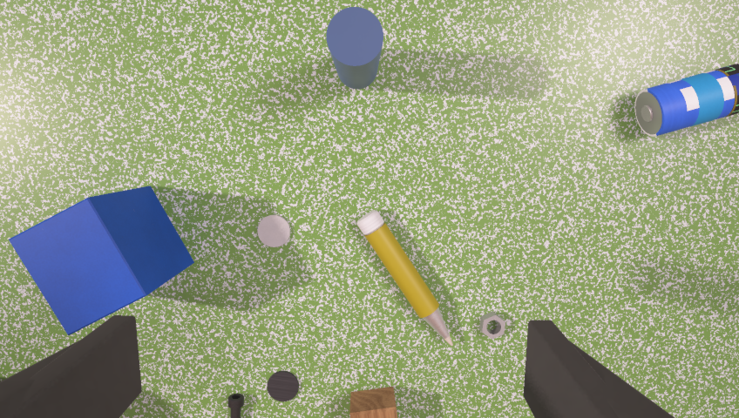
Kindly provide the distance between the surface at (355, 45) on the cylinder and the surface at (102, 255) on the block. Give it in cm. 14.3cm
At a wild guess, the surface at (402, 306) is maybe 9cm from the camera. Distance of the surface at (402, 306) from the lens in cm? 28.8cm
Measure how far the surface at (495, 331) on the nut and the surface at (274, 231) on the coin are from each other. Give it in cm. 14.2cm
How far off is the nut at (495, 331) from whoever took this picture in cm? 28.7cm
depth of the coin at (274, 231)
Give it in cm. 27.9cm
